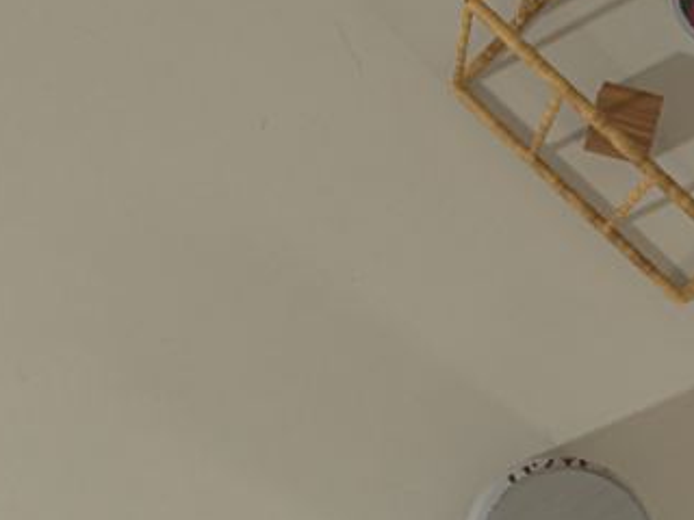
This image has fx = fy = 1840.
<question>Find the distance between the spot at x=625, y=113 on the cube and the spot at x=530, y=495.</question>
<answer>About 20.1 centimeters.</answer>
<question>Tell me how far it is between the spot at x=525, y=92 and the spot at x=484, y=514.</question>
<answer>About 22.3 centimeters.</answer>
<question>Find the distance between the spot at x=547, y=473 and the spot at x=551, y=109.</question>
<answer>About 15.5 centimeters.</answer>
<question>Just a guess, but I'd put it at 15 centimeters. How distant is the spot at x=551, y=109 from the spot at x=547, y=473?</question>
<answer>About 15.5 centimeters.</answer>
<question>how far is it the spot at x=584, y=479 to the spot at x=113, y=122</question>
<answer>About 29.8 centimeters.</answer>
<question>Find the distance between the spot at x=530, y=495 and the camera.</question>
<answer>About 78.2 centimeters.</answer>
